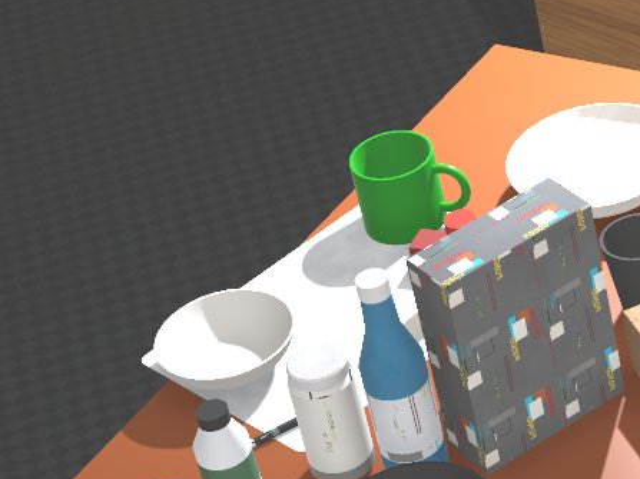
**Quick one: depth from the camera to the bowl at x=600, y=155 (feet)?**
Roughly 9.5 ft.

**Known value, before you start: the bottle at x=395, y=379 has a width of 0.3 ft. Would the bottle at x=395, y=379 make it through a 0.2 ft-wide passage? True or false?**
False

